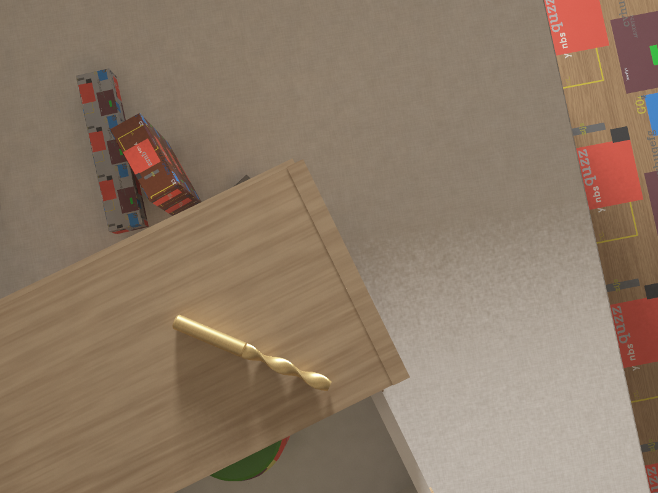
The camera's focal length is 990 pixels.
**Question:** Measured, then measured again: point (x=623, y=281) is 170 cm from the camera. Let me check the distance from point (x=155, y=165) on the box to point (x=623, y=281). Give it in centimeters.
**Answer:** 105 centimetres

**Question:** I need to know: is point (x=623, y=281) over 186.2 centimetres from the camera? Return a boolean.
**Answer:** False

